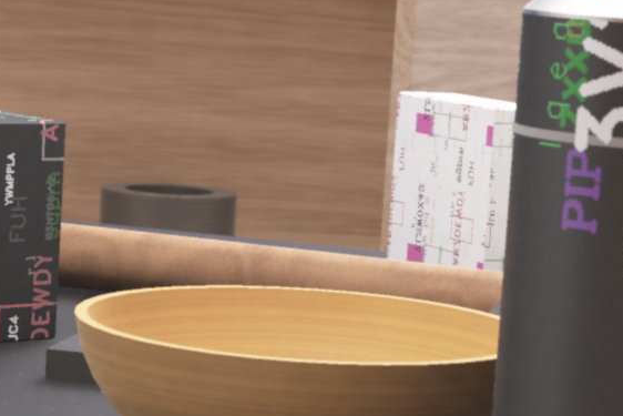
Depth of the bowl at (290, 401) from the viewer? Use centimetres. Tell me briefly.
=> That's 56.7 cm.
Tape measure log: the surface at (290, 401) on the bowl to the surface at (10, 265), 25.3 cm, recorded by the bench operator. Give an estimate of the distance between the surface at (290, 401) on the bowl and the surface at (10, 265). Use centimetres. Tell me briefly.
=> From what you told me, 25.3 cm.
